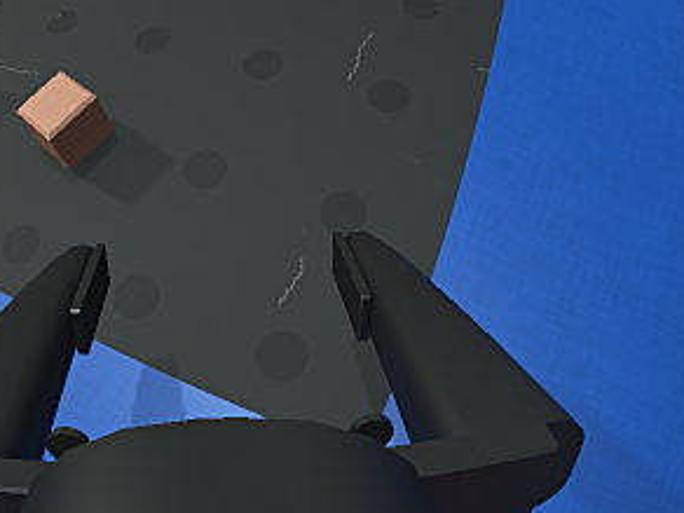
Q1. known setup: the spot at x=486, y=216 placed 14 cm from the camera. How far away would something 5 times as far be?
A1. 70 cm.

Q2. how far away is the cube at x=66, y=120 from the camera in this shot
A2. 13.4 cm.

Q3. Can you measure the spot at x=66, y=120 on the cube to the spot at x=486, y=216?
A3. 10.4 cm.

